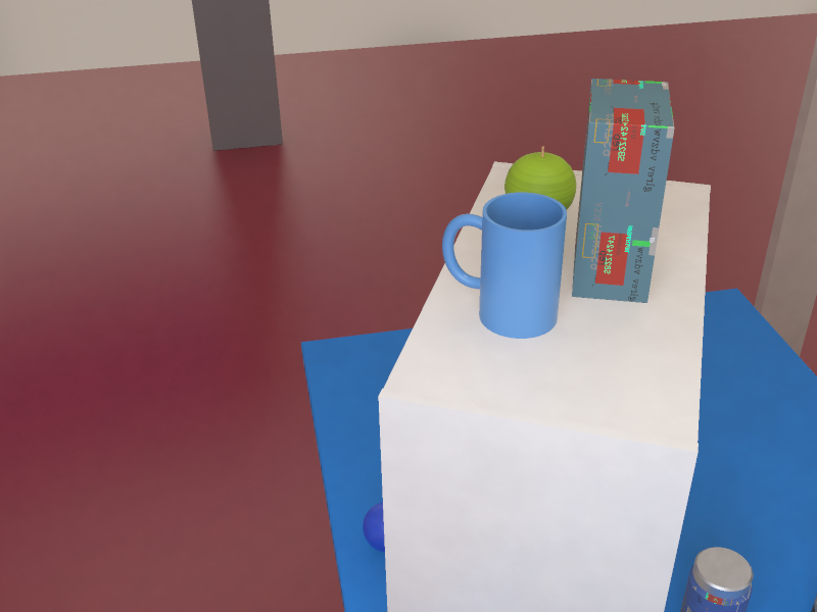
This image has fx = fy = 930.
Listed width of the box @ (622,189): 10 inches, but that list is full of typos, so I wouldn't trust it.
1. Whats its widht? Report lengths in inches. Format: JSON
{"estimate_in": 2.6}
